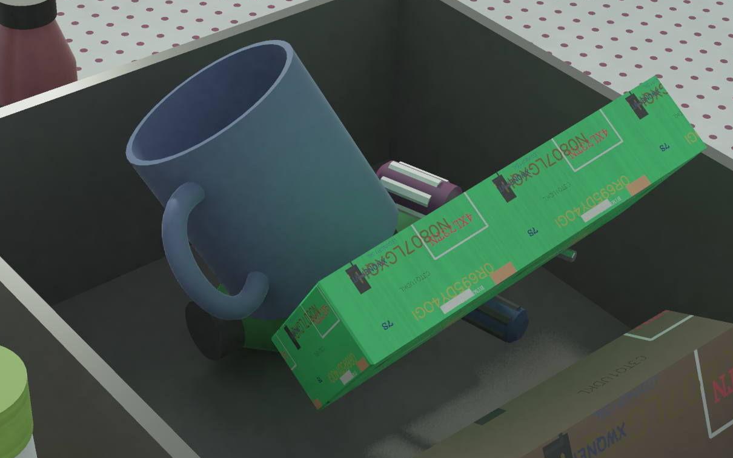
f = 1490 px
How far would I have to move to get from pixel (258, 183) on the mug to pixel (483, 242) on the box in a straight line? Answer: About 10.2 cm, straight-line.
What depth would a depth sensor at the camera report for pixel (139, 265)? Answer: It's roughly 76.8 cm from the lens.
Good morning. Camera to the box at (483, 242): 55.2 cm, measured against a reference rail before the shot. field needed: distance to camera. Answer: 55.2 cm, going by the figure you gave.
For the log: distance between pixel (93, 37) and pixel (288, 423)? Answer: Straight line: 202.9 cm.
